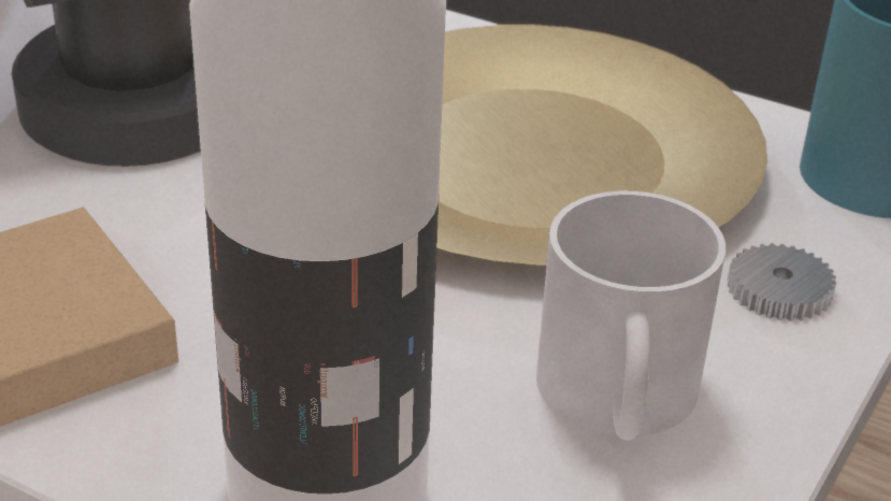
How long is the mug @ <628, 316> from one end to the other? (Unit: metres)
0.113
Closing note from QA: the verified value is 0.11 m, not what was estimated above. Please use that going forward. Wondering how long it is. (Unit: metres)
0.11
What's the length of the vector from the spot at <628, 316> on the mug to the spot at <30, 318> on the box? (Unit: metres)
0.272
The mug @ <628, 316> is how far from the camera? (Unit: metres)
0.627
